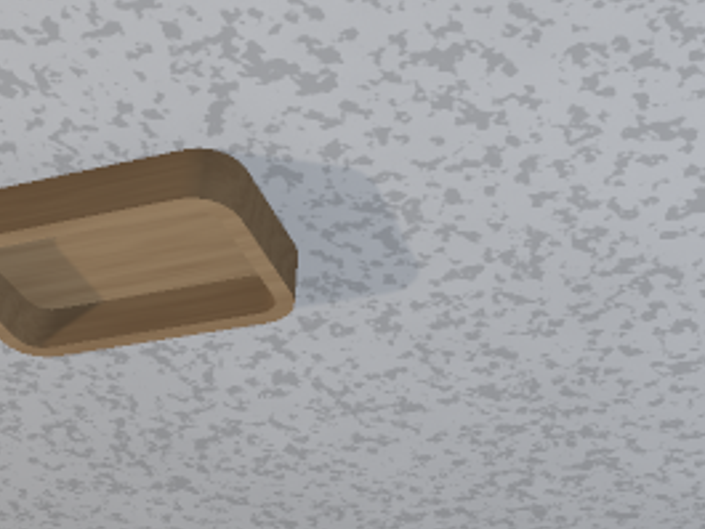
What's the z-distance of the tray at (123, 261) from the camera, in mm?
375 mm
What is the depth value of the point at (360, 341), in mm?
415 mm
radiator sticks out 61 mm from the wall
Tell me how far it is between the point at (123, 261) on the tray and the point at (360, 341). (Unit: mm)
90 mm
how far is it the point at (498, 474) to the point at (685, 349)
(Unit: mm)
114 mm
